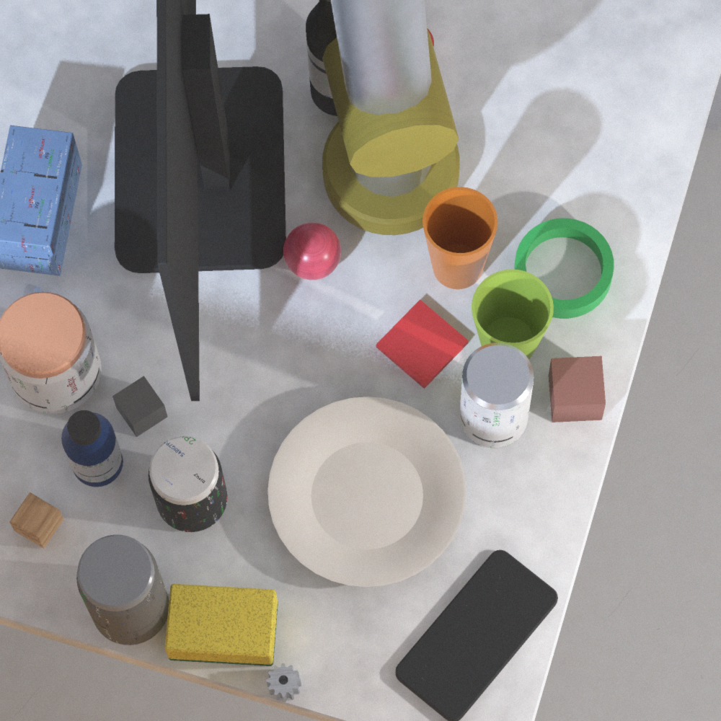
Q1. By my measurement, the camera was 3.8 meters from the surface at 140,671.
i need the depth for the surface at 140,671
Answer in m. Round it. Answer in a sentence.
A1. You said it's 3.8 meters.

